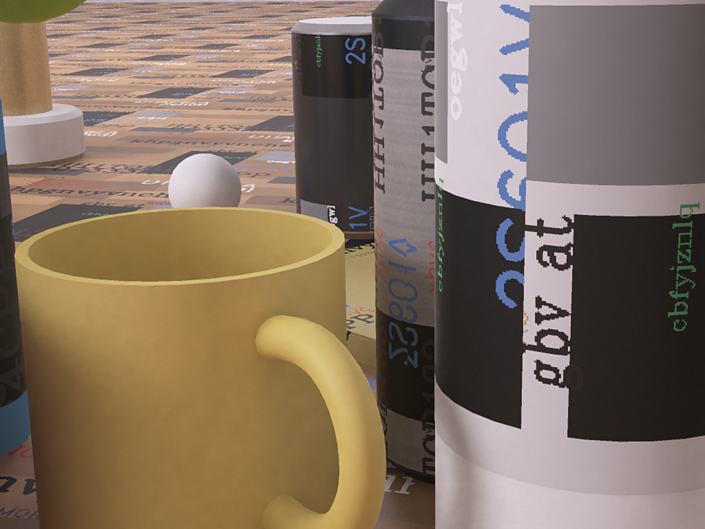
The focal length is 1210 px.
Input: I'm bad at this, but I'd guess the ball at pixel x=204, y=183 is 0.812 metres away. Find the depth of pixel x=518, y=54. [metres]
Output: 0.228 meters
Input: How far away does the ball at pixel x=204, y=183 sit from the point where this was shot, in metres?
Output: 0.639 meters
